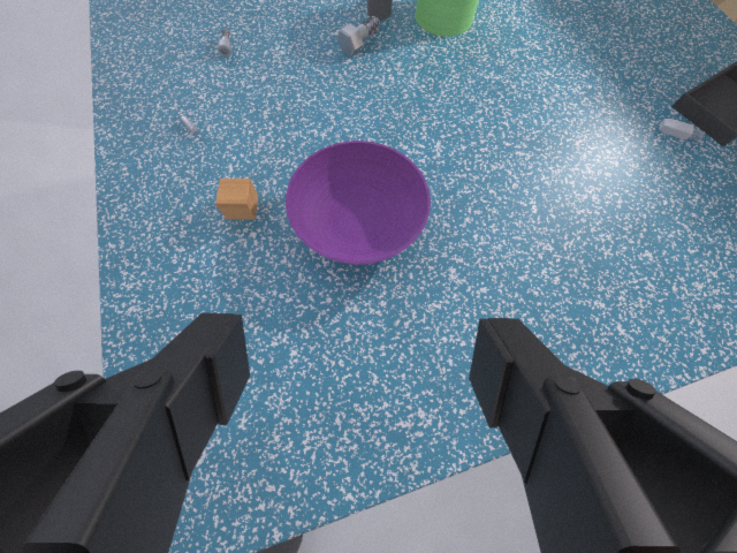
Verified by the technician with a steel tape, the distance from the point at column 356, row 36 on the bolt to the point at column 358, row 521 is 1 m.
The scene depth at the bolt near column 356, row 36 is 0.469 m.
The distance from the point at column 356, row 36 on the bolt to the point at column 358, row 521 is 1 m.
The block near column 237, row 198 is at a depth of 0.36 m.
